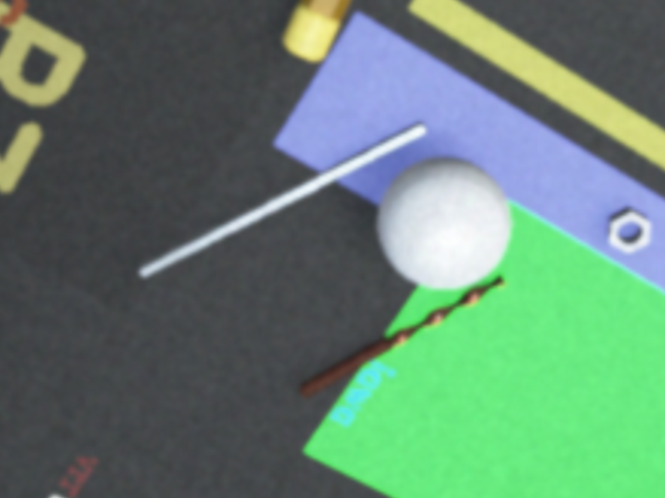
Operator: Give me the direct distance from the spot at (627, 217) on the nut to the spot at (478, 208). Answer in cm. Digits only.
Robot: 4.7
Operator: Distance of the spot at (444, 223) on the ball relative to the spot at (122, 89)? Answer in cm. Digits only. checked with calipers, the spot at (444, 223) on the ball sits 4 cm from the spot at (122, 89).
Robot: 4
